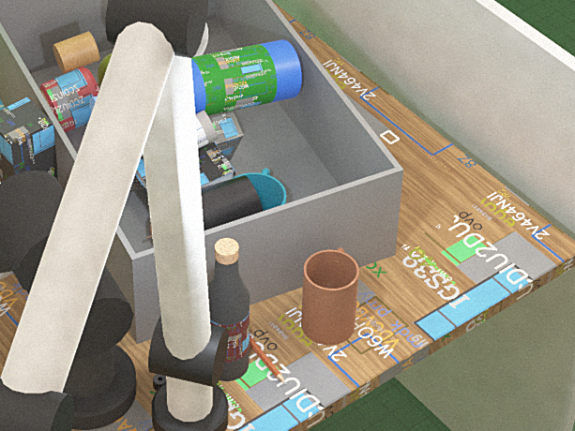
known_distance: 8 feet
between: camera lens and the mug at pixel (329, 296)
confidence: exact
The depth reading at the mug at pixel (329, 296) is 8 feet.
